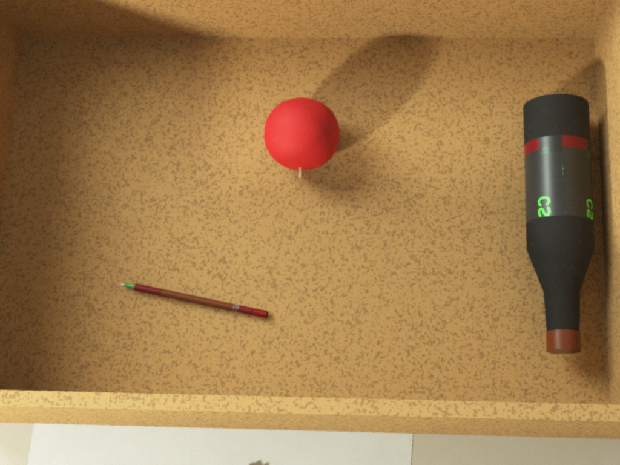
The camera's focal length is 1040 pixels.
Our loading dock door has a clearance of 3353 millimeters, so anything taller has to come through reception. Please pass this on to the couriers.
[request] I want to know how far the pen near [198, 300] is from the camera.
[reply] 971 millimeters
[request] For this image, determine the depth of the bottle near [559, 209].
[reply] 917 millimeters
